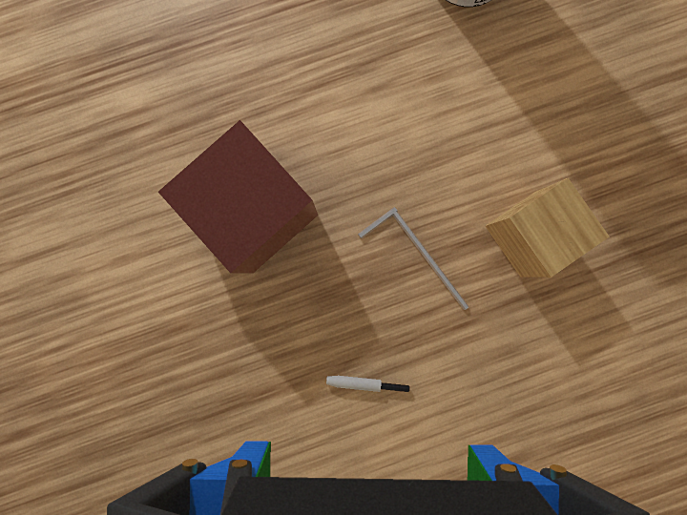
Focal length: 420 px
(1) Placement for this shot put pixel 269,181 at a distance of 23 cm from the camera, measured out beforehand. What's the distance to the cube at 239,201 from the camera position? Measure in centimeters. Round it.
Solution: ~23 cm
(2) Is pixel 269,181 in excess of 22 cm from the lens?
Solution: yes
